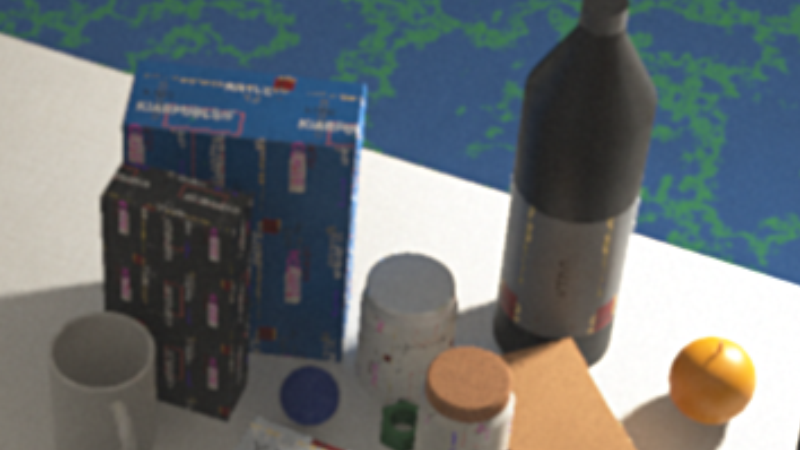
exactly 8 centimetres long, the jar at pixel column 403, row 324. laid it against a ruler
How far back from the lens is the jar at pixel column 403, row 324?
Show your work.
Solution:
Actual size = 8.0 cm, as given
Edge pixels: (401, 400), (413, 251)
Size in the image = √((413 - 401)² + (400 - 251)²) = 149 px
Focal length ≈ 2420 px
Distance from the camera = focal length × actual size / size in the image = 2420 × 8.0 / 149 = 129.9 cm
